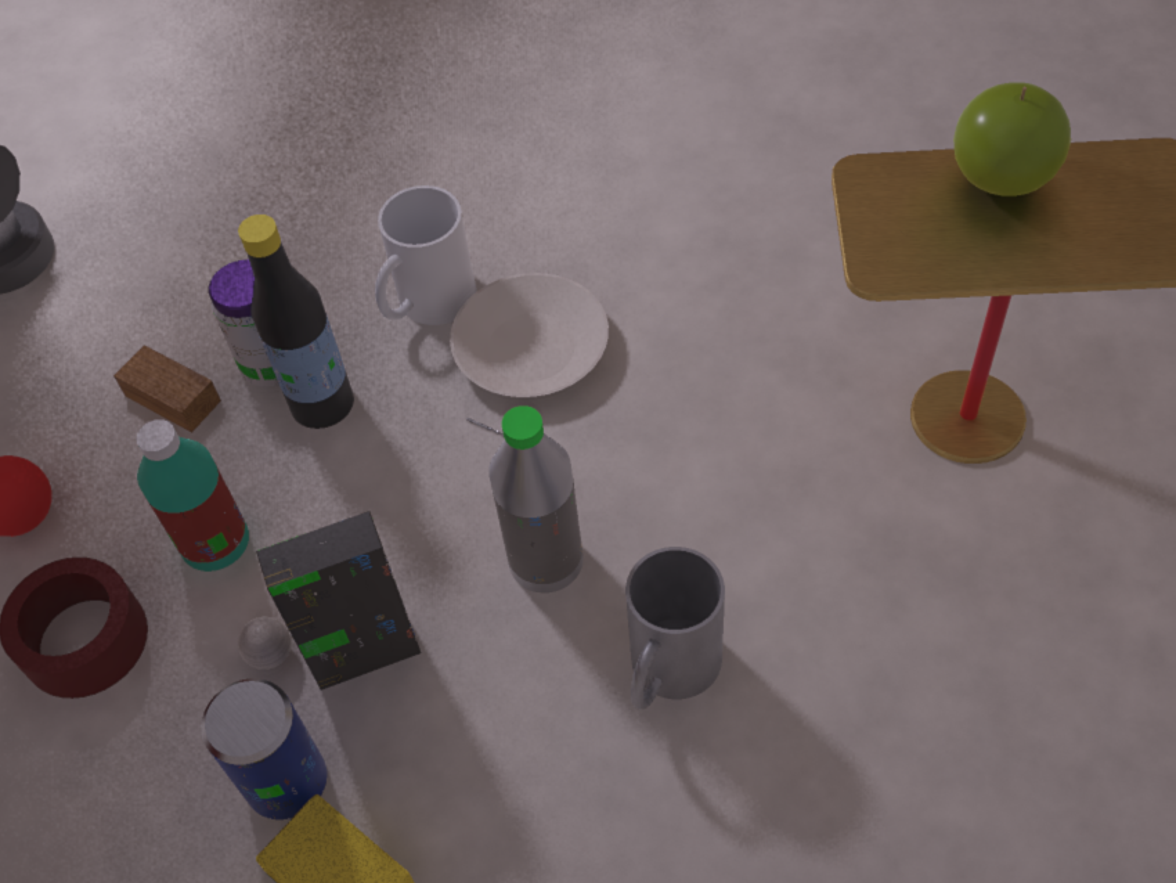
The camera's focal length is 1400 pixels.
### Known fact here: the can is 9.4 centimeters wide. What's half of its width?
4.7 centimeters.

